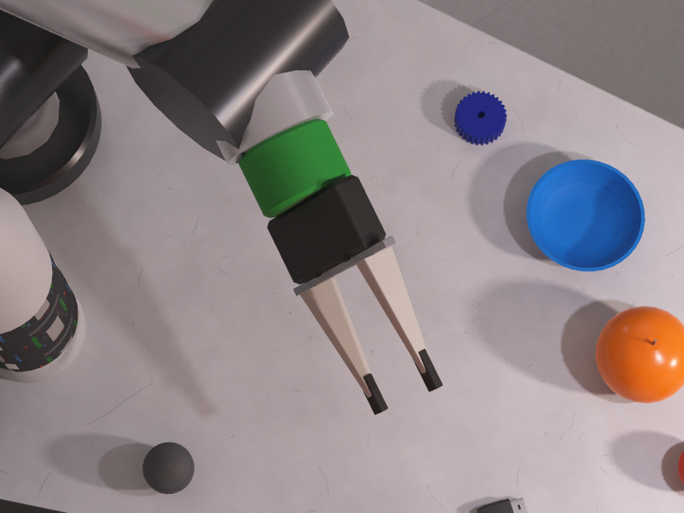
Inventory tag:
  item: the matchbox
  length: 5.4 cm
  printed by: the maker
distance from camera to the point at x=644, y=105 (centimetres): 211.2
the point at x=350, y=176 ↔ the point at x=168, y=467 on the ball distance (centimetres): 27.8
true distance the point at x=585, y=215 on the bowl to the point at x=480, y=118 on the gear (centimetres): 11.8
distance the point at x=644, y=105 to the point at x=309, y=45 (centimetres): 110.4
